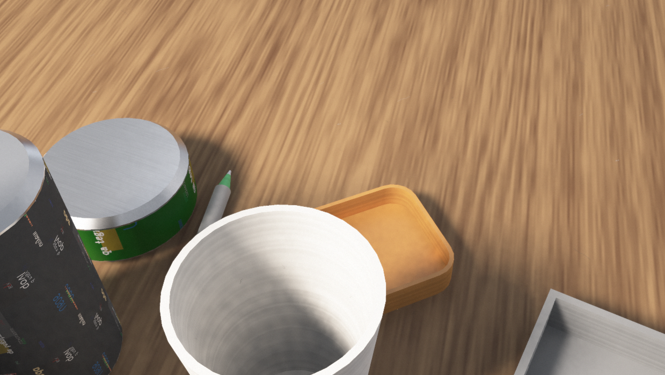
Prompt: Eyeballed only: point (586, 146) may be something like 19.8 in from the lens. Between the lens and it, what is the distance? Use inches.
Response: 16.8 in

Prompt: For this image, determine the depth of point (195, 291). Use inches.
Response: 10.1 in

